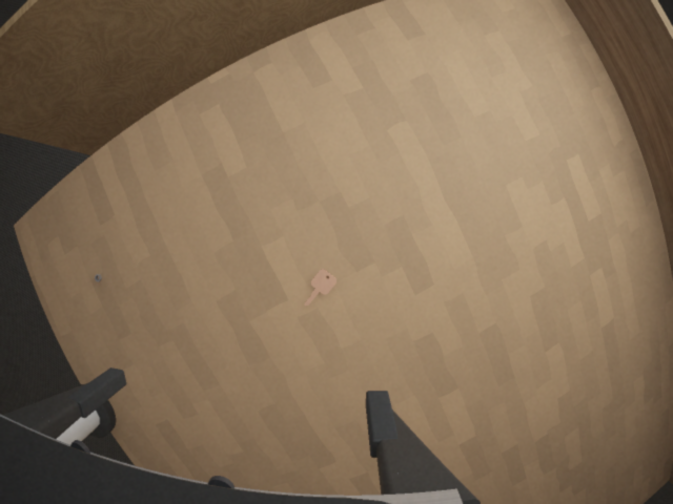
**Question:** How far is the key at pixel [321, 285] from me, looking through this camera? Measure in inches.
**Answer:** About 16.1 in.

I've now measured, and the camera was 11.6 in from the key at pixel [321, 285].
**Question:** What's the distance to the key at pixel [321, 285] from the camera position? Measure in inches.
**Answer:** 11.6 in.

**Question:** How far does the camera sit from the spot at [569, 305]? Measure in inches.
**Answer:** About 11.9 in.

